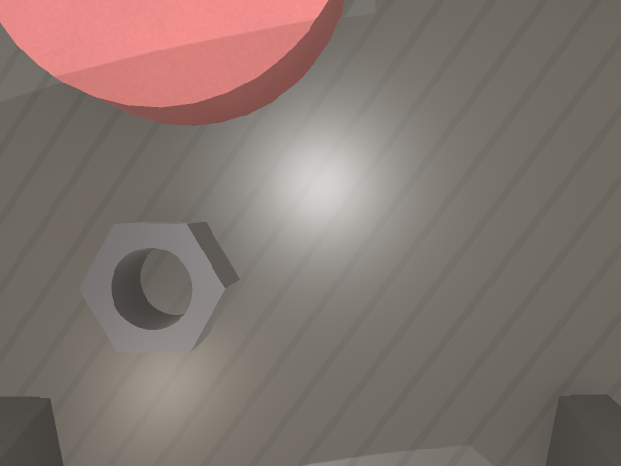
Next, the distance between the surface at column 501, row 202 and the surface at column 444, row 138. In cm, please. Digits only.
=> 1.8
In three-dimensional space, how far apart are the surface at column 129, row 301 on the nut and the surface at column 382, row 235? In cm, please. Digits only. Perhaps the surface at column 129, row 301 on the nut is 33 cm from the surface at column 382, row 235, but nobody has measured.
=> 5.6
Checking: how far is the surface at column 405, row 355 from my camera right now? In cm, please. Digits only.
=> 10.2
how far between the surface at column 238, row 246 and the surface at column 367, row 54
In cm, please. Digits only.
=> 5.1
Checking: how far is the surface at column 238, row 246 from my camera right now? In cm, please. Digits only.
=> 10.3
